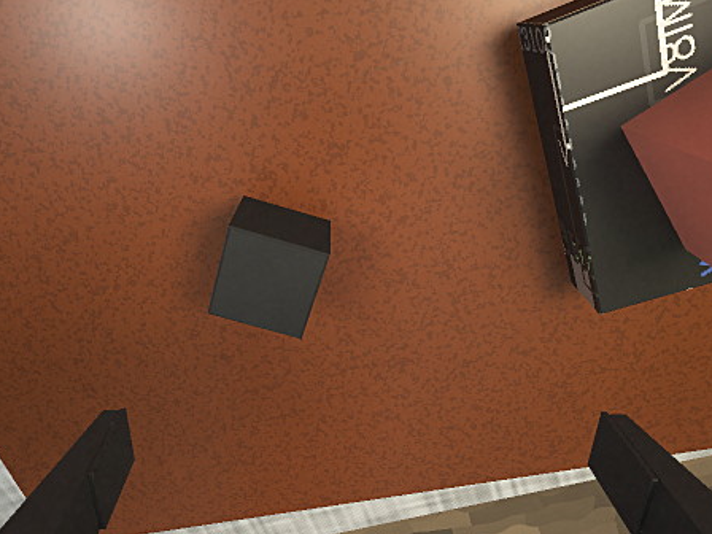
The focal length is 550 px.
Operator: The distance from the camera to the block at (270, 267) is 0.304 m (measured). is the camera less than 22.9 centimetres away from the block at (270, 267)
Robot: No
